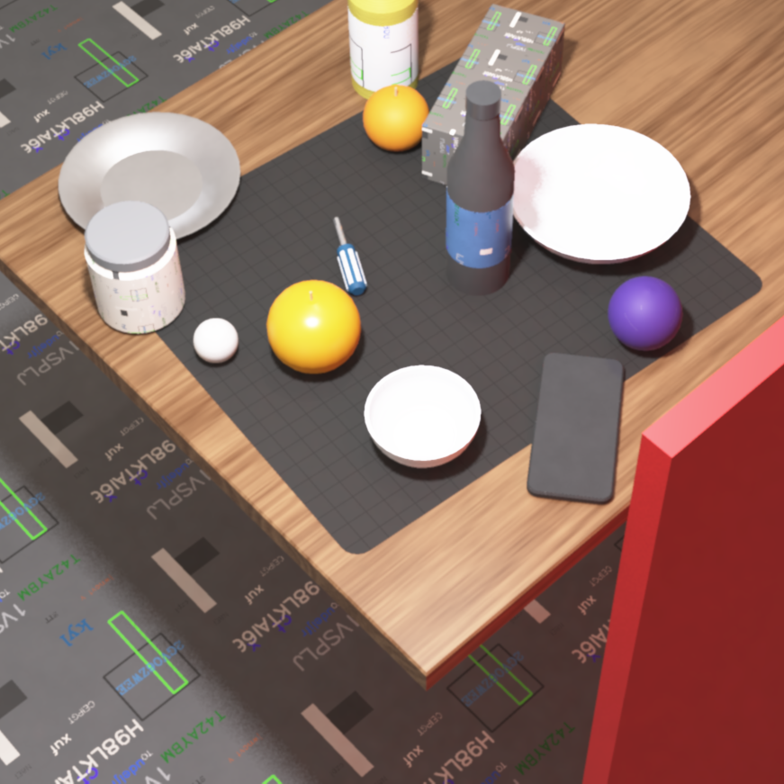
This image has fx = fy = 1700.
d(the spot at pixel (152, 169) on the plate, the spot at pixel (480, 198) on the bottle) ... 0.38 m
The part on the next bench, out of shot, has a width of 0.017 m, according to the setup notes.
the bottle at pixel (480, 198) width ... 0.06 m
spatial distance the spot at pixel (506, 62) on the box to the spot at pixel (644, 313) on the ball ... 0.33 m
